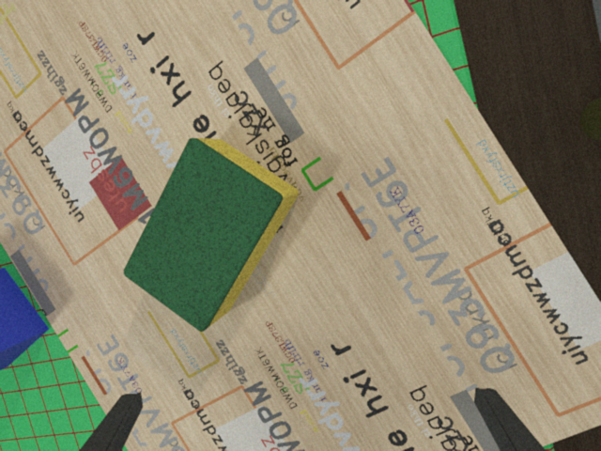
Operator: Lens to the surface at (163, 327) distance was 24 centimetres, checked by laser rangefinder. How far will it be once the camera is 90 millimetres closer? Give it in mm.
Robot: 150 millimetres
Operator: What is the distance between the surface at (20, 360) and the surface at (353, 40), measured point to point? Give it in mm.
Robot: Around 255 millimetres
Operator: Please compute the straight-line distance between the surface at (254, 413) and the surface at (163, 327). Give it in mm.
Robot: Around 64 millimetres
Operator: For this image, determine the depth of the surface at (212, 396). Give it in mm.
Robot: Around 238 millimetres
